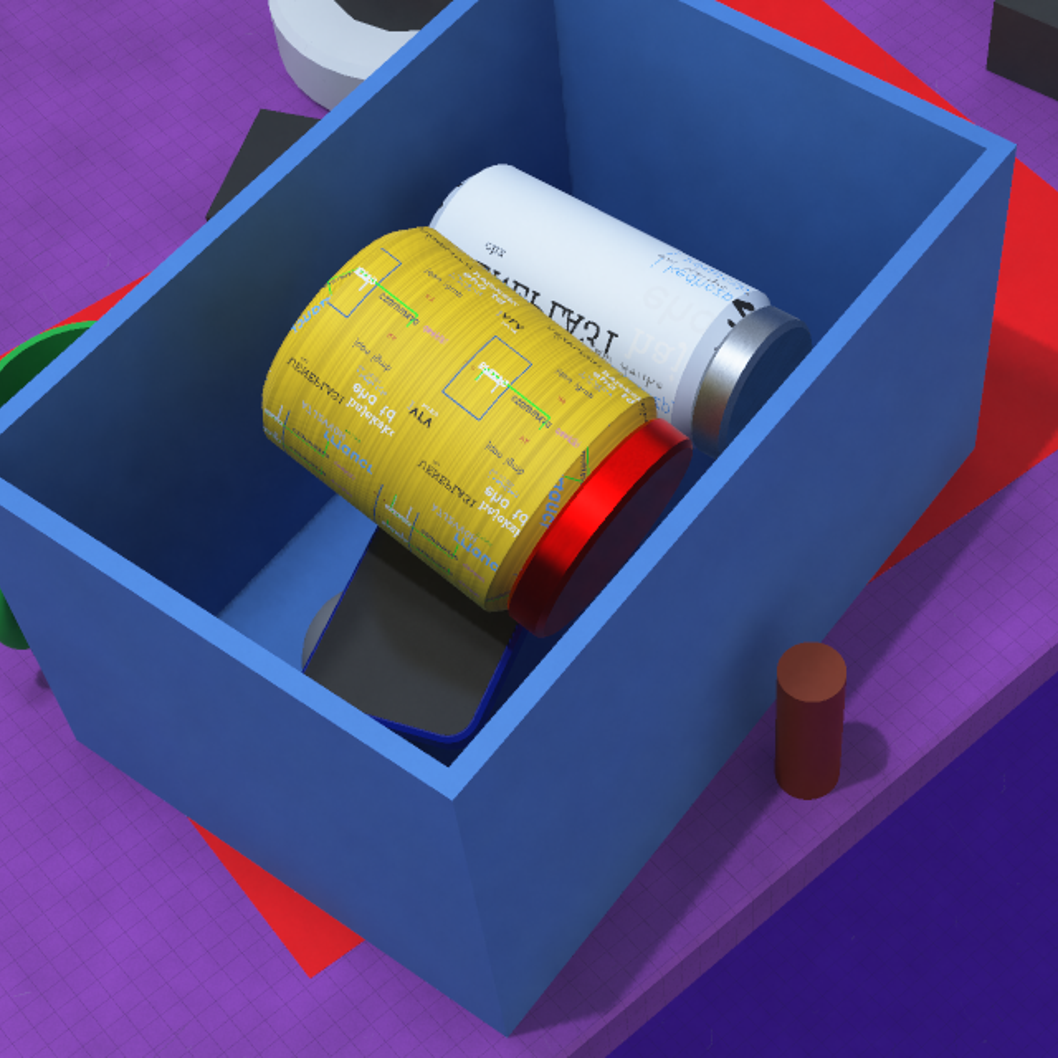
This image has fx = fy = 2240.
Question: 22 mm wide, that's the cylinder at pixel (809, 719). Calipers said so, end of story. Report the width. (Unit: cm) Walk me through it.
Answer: Real size: about 2.2 cm (as stated)
No estimate is needed, so the answer is 2.2 cm.
